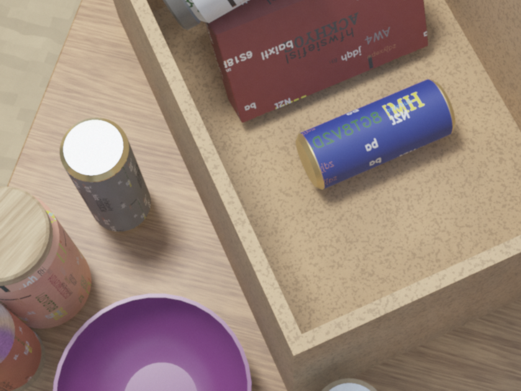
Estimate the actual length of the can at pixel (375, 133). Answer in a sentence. The true length of the can at pixel (375, 133), not its pixel size, is 13.8 centimeters.
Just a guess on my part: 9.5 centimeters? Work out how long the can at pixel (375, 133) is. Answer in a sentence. The longest visible dimension of the can at pixel (375, 133) is 13.8 centimeters.
